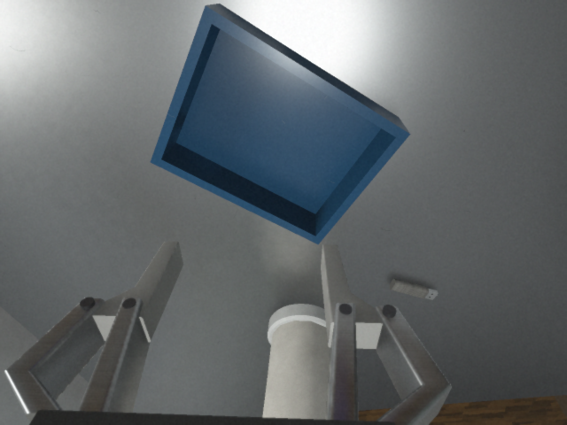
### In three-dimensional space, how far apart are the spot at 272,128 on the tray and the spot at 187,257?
184 millimeters.

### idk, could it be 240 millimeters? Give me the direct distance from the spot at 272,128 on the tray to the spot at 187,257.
184 millimeters.

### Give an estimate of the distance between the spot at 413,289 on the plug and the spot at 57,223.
398 millimeters.

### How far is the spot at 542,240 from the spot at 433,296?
119 millimeters.

